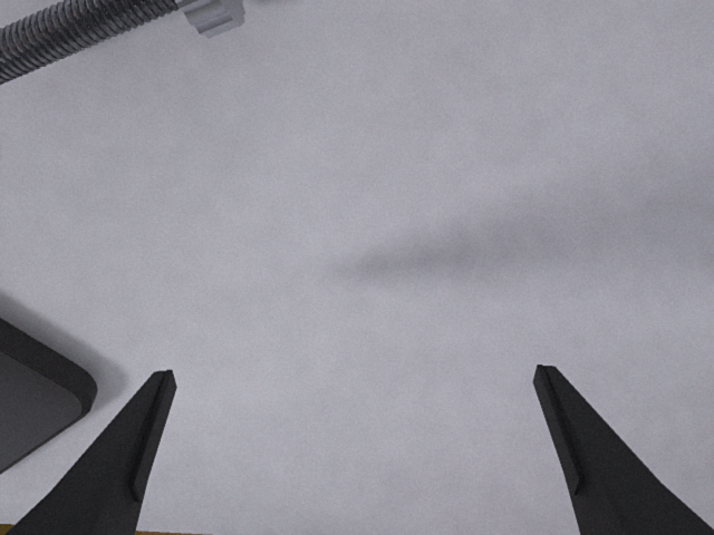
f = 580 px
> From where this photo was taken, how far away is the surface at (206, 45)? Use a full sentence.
The surface at (206, 45) sits 10.9 cm from the camera.
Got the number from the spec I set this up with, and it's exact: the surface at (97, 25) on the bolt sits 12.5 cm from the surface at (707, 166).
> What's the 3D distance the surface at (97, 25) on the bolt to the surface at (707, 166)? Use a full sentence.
Between the surface at (97, 25) on the bolt and the surface at (707, 166), the distance is 12.5 cm.
